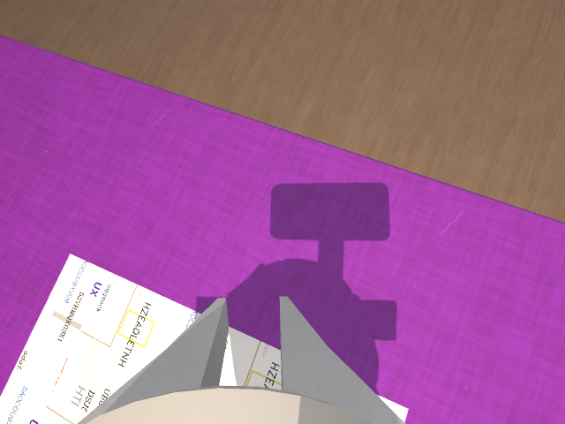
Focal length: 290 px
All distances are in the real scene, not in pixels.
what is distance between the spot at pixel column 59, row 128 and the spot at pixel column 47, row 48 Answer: approx. 144.7 centimetres
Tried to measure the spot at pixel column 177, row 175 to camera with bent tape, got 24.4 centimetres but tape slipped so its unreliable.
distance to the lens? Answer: approx. 26 centimetres
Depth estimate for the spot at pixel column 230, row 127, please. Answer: approx. 26.1 centimetres
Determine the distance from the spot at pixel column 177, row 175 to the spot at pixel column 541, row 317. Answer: approx. 29.1 centimetres
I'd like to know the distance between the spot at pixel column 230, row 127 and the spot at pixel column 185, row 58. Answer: approx. 107.8 centimetres
